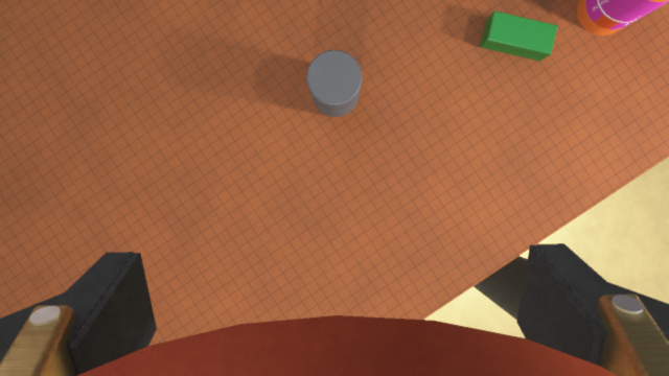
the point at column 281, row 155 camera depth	40.4 centimeters
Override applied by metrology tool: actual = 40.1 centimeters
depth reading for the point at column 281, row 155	40.1 centimeters
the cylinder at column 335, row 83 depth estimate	33.9 centimeters
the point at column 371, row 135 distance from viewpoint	40 centimeters
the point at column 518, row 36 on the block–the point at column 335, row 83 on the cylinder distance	15.5 centimeters
